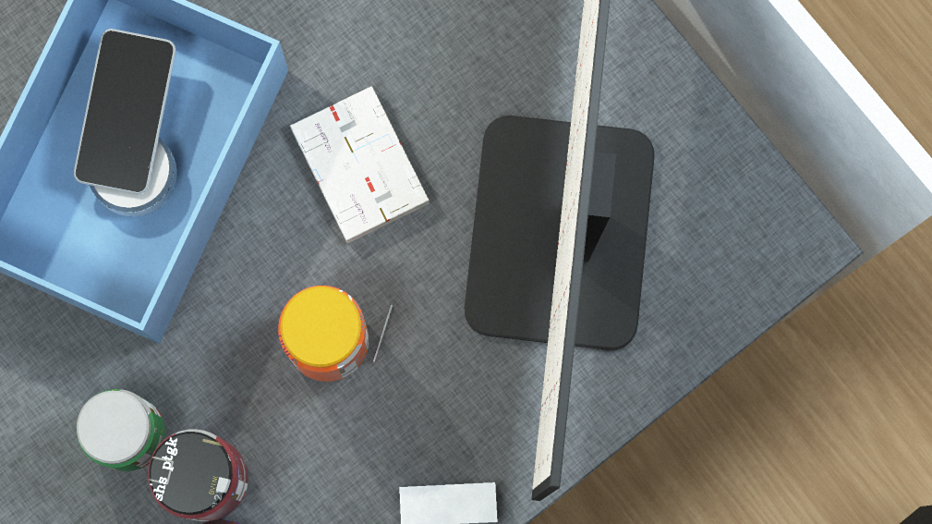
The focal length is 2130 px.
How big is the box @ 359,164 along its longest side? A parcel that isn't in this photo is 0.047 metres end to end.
0.13 metres, roughly.

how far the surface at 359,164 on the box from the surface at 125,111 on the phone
I get 0.23 metres.

